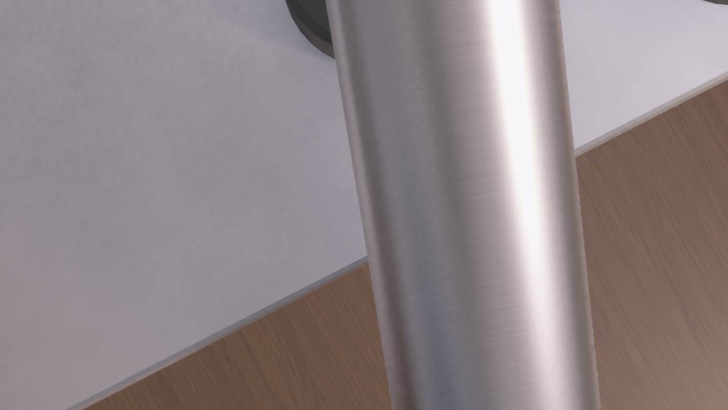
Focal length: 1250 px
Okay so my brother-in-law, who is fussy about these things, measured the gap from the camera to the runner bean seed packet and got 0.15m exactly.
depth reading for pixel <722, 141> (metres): 1.52
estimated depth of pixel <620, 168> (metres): 1.51
